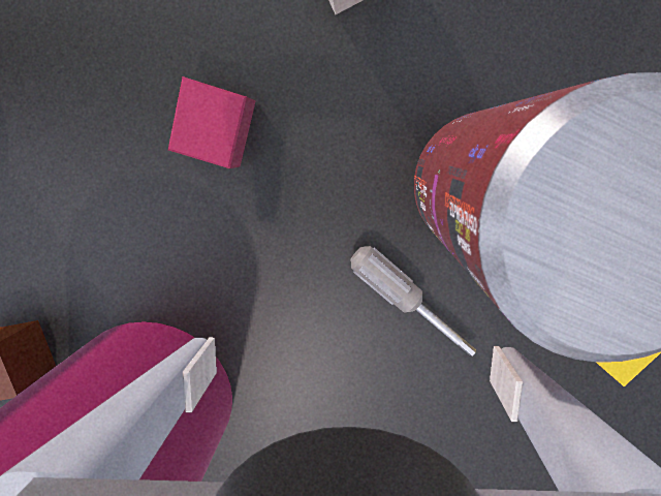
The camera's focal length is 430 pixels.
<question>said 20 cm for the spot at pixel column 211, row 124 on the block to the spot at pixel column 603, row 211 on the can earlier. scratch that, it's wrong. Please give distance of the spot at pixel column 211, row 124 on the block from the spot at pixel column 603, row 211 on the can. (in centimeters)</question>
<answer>About 15.6 cm.</answer>
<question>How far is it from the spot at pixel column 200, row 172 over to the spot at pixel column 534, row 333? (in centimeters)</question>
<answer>About 17 cm.</answer>
